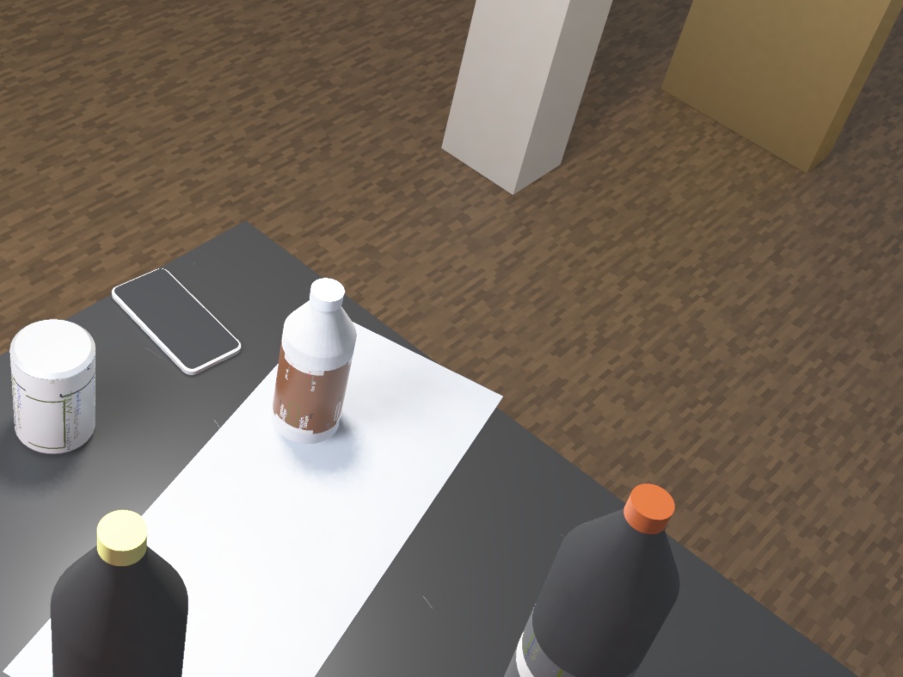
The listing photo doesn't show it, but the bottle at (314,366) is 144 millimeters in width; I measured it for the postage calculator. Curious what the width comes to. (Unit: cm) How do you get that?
Real size ≈ 14.4 cm (from the question)
So the width is 14.4 cm.
